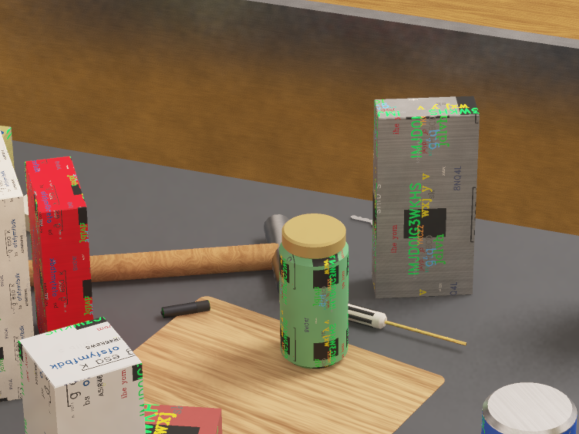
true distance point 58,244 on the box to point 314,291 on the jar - 22 centimeters
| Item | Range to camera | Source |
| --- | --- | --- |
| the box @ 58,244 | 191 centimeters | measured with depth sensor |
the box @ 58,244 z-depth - 191 centimeters
